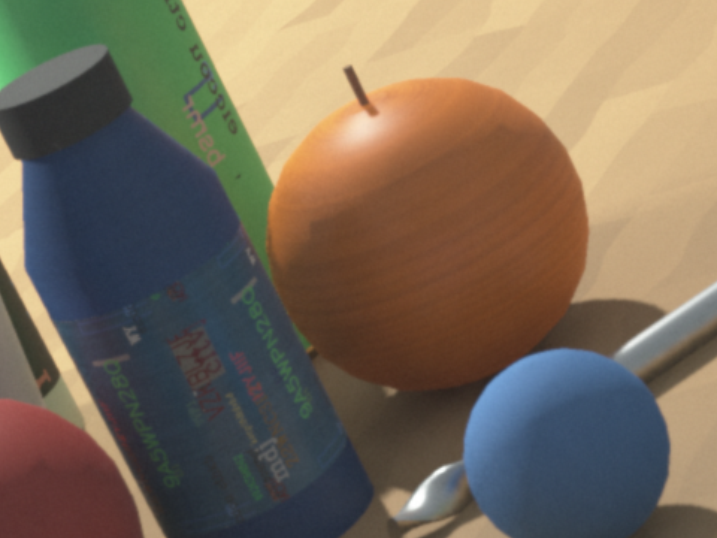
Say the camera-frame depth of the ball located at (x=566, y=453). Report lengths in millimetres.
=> 703
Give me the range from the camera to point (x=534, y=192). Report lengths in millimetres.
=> 819
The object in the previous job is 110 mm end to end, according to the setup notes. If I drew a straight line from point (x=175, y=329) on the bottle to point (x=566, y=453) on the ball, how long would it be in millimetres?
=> 112
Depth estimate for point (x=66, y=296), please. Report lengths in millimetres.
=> 778
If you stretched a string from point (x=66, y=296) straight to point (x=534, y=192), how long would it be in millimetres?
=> 116
